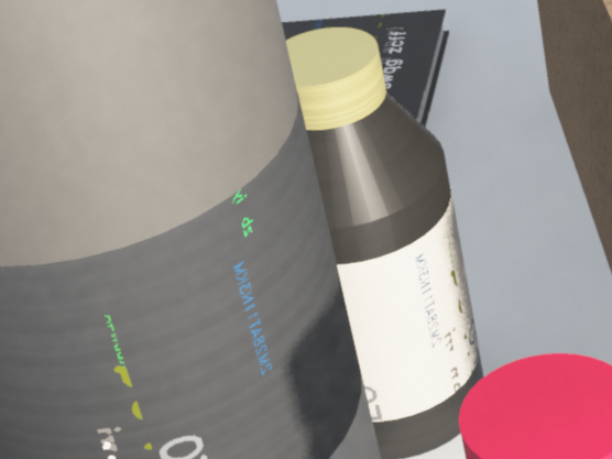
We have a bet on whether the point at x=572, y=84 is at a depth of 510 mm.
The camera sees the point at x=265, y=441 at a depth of 359 mm.
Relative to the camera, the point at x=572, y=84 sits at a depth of 552 mm.
